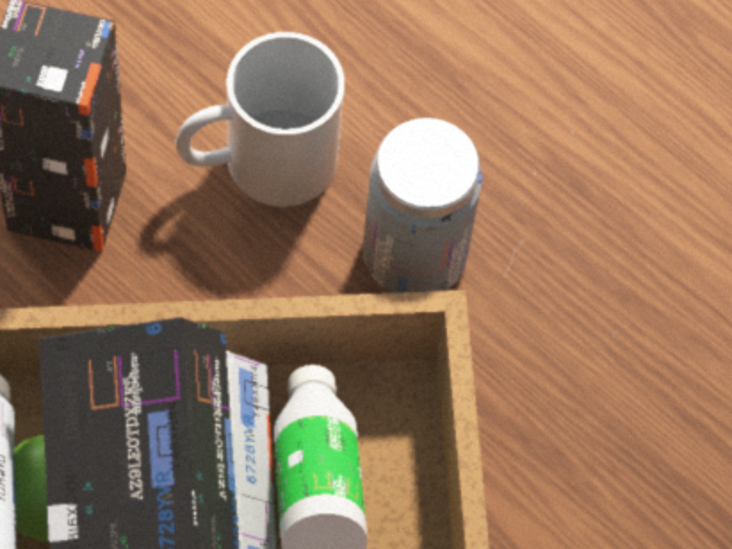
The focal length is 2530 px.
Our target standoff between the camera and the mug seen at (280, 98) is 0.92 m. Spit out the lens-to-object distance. 1.72 m.
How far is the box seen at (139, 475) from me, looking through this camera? 1.46 m.
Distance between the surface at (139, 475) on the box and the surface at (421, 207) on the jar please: 0.25 m.
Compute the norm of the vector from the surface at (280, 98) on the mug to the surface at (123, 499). 0.36 m.
